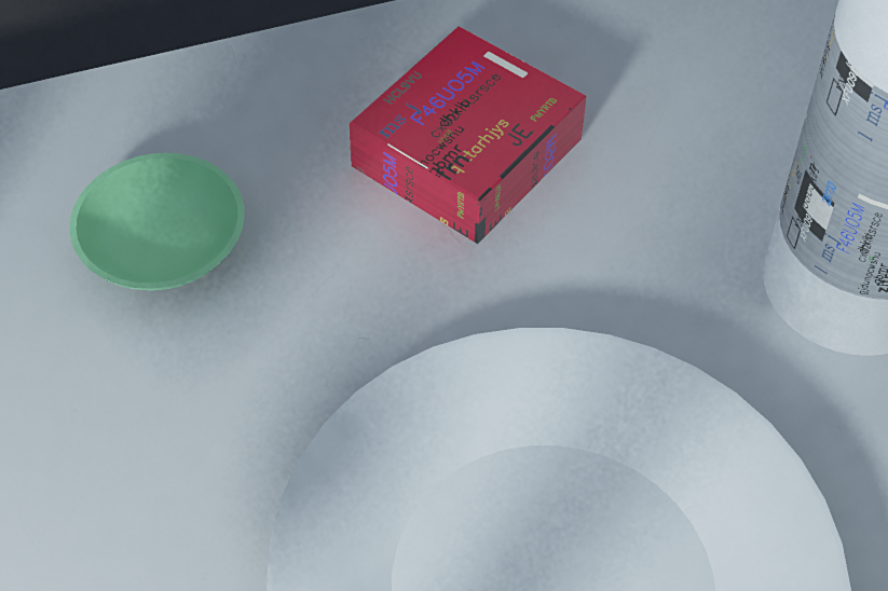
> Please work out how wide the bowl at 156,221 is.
About 7.6 cm
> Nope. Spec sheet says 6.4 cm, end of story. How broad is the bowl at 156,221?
6.4 cm
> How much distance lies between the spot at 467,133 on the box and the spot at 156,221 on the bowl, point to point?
About 12.3 cm
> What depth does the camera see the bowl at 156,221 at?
About 58.3 cm
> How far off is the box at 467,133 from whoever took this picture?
About 57.9 cm
